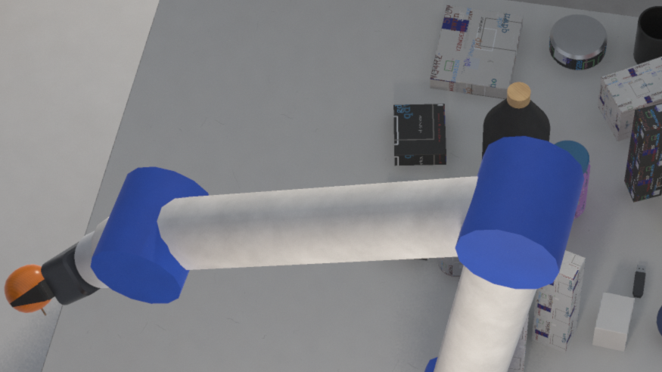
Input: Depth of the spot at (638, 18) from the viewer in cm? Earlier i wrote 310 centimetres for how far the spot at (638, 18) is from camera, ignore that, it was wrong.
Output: 287
